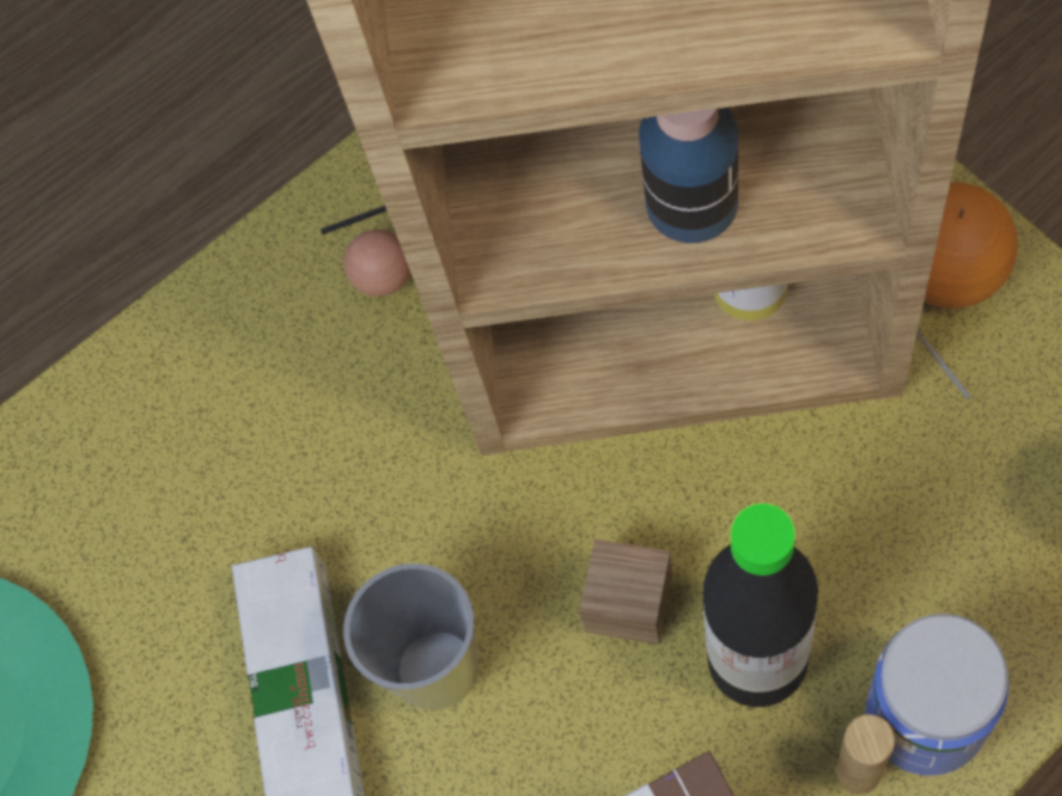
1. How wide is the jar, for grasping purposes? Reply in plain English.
Around 69 millimeters across.
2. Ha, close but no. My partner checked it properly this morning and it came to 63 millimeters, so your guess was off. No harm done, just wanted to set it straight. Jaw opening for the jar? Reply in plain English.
63 millimeters
